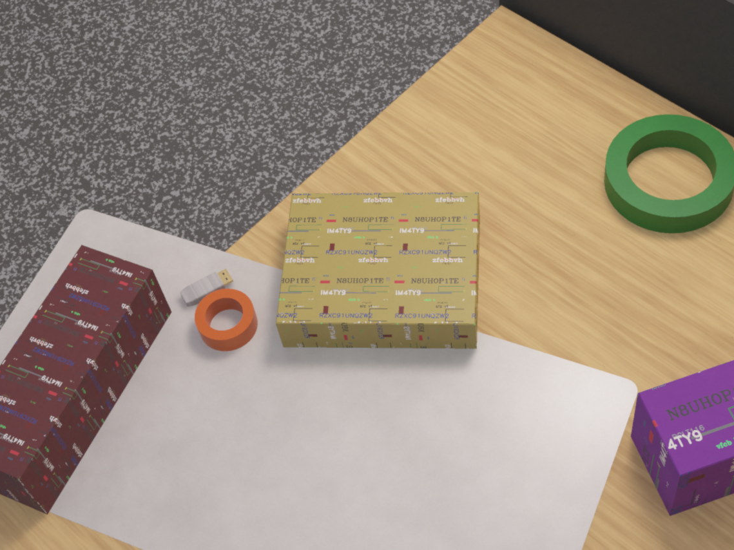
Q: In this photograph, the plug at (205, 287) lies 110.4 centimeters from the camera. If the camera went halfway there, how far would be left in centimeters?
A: 55.2 centimetres
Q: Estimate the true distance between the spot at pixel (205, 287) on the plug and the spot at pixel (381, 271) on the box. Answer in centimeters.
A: 16.2 centimetres
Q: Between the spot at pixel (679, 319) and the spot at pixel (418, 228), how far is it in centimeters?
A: 23.2 centimetres
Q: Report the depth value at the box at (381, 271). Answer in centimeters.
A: 105.5 centimetres
